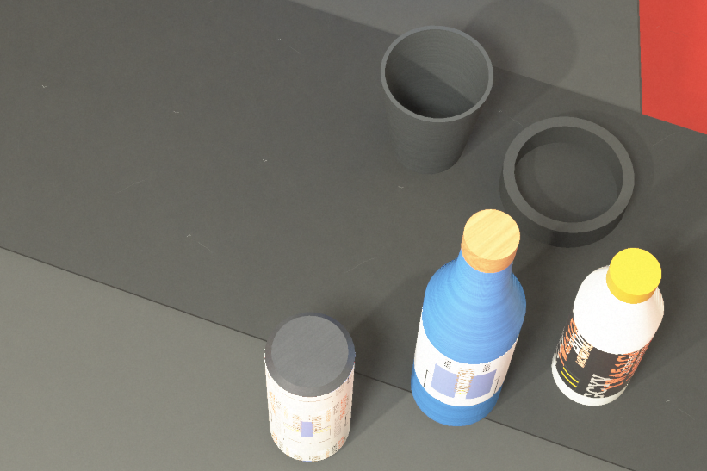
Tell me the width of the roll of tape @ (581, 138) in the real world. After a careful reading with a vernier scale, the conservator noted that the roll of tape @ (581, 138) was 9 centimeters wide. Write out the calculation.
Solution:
Actual size = 9.0 cm (given)
There's nothing to calculate: the width is 9.0 cm.
